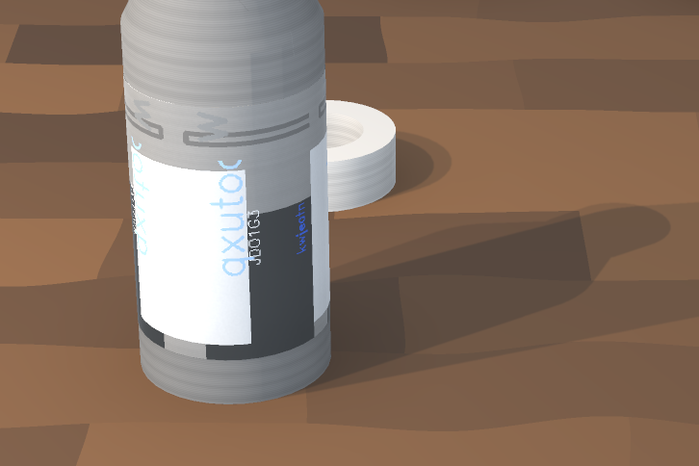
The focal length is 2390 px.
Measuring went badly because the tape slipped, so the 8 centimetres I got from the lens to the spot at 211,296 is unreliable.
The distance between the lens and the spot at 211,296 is 70 centimetres.
